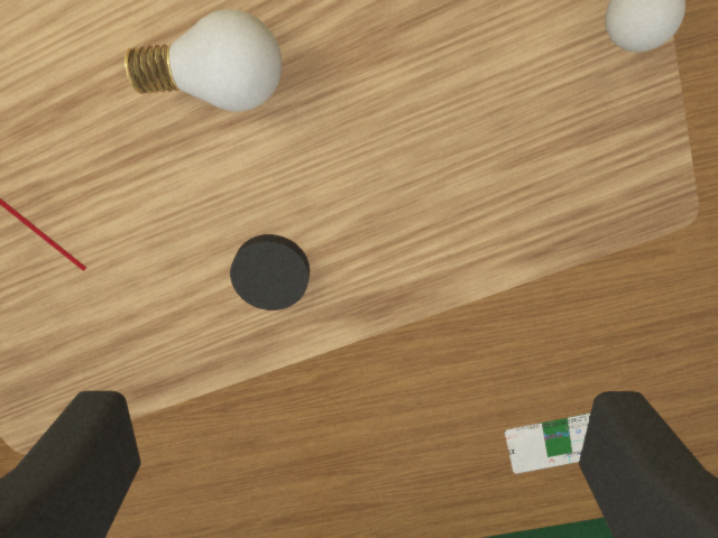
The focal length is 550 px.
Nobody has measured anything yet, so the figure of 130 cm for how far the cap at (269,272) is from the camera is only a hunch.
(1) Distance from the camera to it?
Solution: The camera is 39.2 cm from the cap at (269,272).
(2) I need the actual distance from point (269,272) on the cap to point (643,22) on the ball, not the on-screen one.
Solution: ~27.2 cm
